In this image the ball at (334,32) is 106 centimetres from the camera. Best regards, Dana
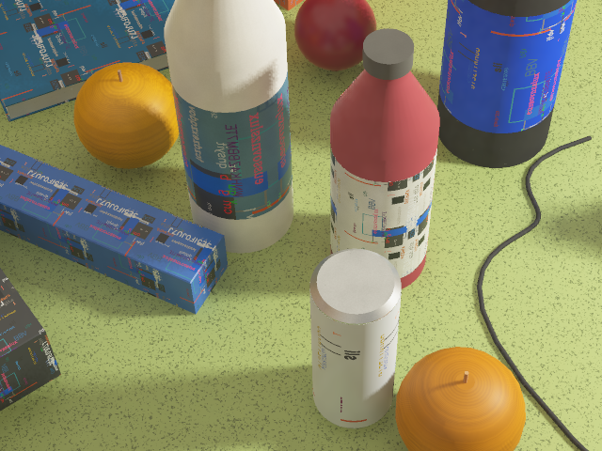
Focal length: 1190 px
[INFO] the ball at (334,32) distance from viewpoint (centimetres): 106
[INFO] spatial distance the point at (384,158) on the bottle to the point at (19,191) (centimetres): 33
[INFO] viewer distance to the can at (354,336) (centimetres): 78
